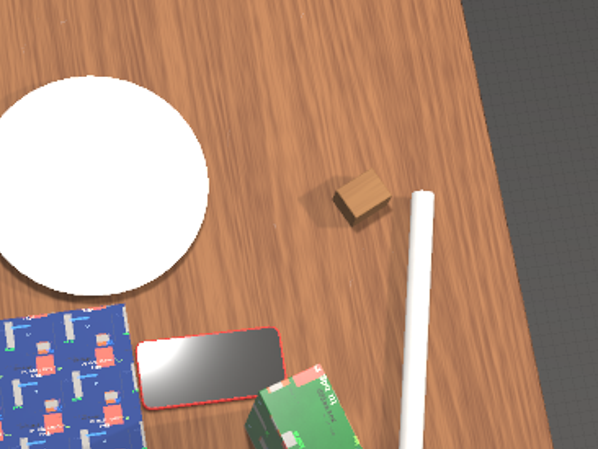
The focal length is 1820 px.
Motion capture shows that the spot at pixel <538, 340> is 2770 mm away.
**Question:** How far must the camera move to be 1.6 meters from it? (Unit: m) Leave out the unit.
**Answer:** 1.17

